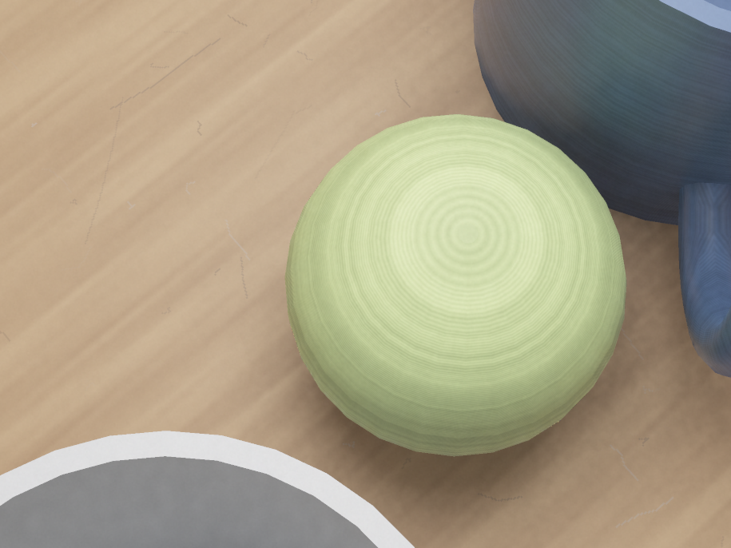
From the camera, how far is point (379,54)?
0.256 m
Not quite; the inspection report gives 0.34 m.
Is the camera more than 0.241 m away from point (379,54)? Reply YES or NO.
YES
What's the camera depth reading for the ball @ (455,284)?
0.249 m
